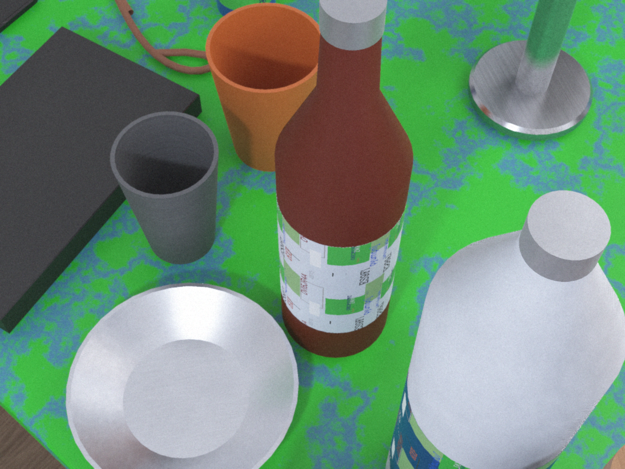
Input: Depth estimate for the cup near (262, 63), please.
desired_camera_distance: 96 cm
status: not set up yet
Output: 71 cm
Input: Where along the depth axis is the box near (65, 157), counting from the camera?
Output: 71 cm
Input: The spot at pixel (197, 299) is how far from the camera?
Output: 65 cm
